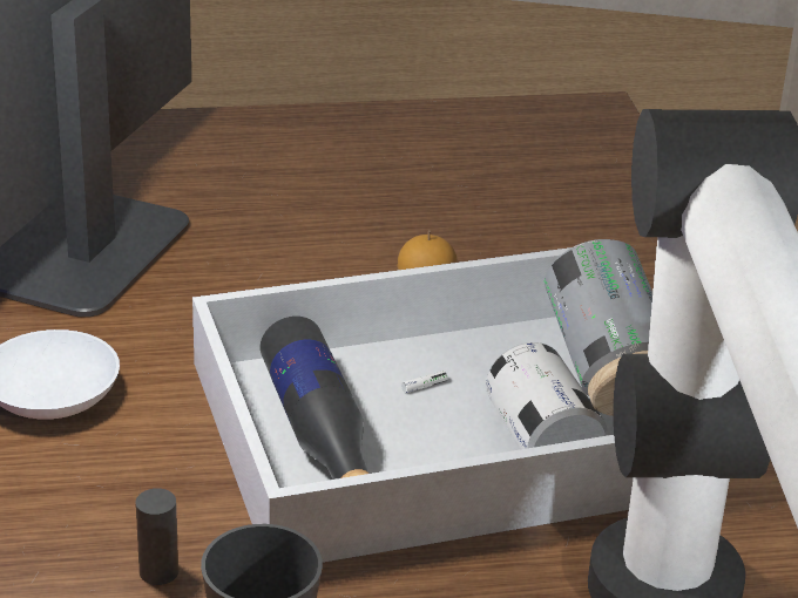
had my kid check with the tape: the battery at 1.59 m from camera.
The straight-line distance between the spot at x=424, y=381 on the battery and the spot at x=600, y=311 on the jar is 0.21 m.
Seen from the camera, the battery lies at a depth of 1.59 m.
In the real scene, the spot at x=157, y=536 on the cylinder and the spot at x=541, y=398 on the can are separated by 0.35 m, point to point.
